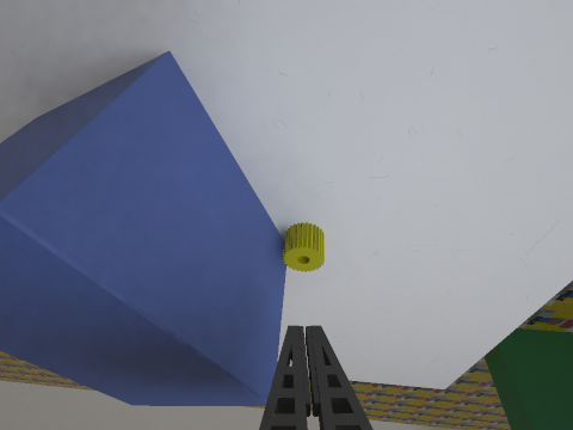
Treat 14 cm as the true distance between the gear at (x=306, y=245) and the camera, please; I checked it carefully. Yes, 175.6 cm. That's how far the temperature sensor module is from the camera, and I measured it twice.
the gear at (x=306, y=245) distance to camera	14 cm
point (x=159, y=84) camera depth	8.9 cm
